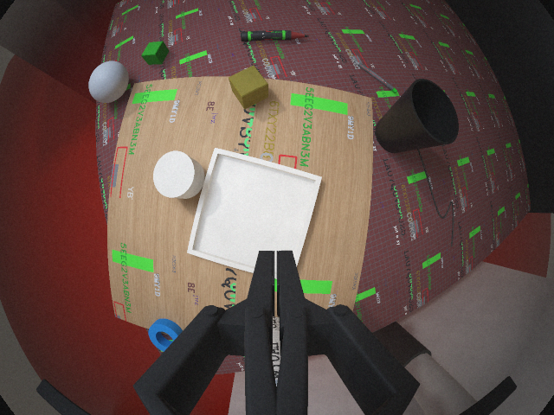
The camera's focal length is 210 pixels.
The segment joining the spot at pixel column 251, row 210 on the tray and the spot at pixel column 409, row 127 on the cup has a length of 22.1 cm.
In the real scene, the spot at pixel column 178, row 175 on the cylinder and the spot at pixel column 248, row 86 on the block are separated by 14.1 cm, point to point.
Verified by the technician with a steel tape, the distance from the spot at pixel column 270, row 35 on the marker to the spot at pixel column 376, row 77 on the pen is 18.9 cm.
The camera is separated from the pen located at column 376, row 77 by 27.4 cm.
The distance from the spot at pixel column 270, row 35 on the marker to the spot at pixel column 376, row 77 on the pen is 18.9 cm.
